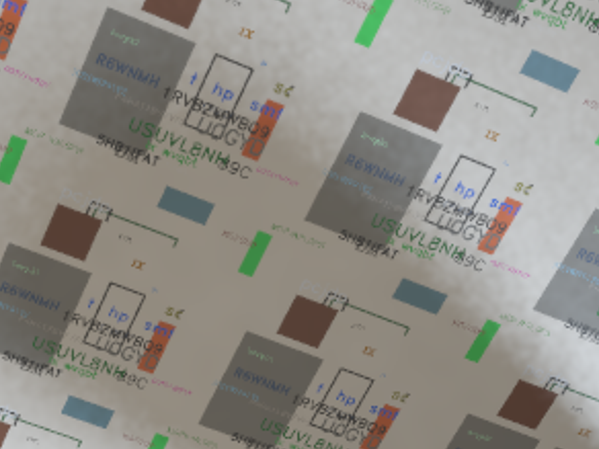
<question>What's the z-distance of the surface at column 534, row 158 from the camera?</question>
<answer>0.244 metres.</answer>
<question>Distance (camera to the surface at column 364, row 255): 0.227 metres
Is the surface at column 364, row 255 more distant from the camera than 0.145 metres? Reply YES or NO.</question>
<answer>YES.</answer>
